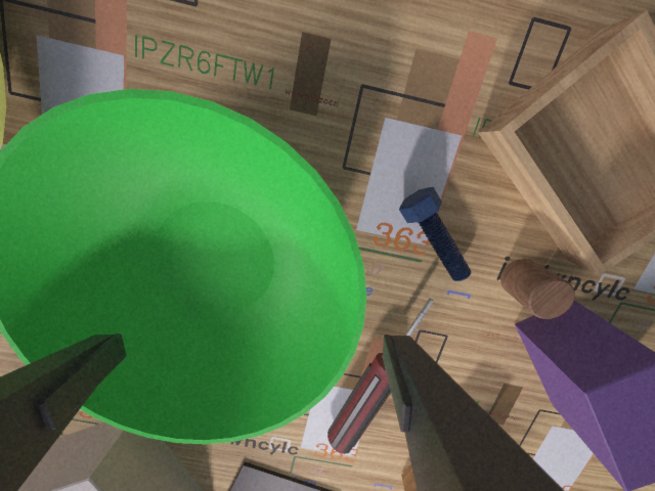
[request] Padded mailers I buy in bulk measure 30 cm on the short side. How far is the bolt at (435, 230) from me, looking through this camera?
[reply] ~16.6 cm
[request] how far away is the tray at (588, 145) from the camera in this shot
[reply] ~16.3 cm
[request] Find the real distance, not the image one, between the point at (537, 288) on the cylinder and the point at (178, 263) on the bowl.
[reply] ~20.2 cm
